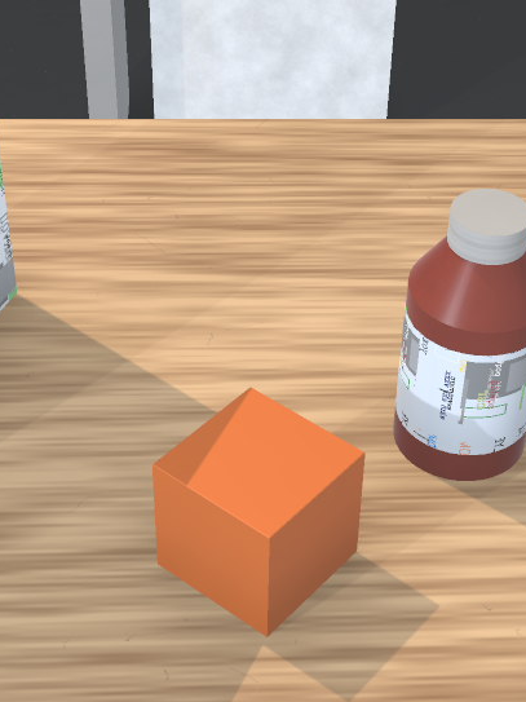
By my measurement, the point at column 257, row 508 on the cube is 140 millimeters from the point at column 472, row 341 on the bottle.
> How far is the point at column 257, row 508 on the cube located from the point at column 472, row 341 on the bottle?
140 millimeters
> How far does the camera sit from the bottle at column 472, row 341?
710 millimeters
